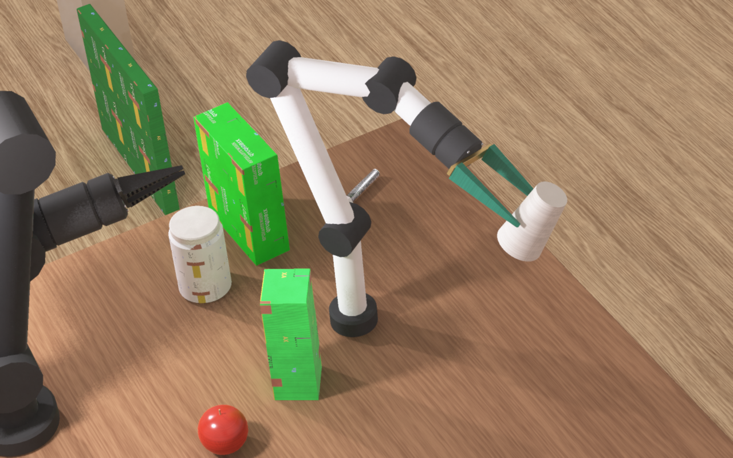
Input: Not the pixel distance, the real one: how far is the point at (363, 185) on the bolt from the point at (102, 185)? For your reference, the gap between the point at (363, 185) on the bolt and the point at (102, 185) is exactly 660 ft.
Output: It looks closer to 2.1 ft, so I'd double-check that 660 ft.
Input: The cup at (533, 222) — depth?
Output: 8.3 ft
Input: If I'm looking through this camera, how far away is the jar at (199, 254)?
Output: 9.4 ft
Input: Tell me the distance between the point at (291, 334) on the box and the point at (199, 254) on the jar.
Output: 0.9 ft
